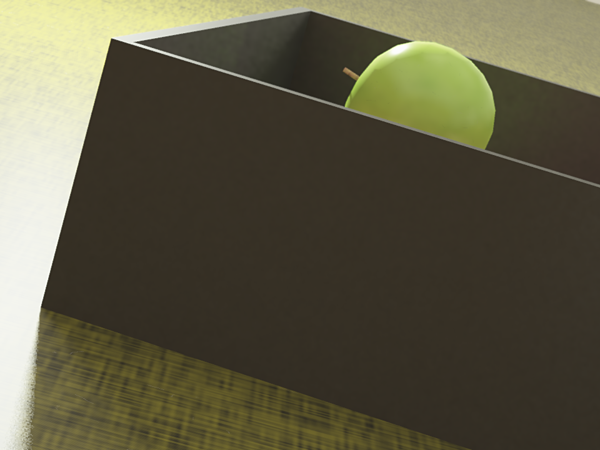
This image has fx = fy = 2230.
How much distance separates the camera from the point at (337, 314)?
Approximately 92.6 cm
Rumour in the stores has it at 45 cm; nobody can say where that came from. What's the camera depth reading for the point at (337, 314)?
Approximately 92.6 cm
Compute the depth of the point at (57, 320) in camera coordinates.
Approximately 94 cm
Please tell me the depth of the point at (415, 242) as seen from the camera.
Approximately 91.5 cm
